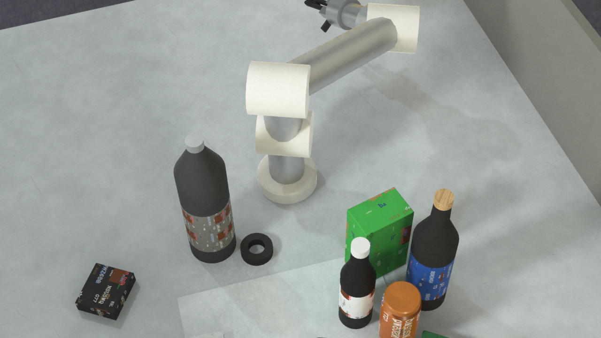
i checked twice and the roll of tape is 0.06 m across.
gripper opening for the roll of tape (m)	0.06
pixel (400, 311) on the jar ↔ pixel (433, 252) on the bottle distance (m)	0.11
